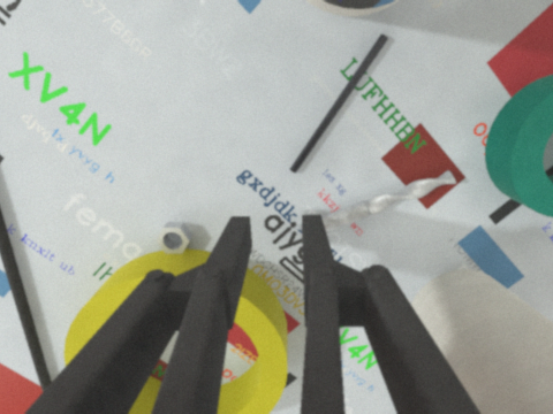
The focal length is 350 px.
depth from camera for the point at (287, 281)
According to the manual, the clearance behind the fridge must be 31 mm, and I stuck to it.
172 mm
